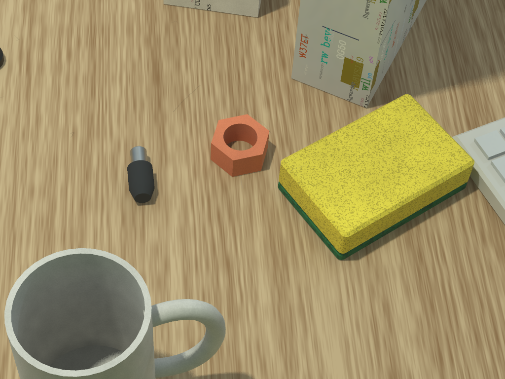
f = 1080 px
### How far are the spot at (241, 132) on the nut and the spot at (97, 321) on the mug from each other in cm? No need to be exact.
17

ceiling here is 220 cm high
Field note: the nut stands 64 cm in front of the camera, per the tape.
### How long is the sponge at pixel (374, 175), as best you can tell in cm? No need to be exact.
10

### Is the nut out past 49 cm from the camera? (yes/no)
yes

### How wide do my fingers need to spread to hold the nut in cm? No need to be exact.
3

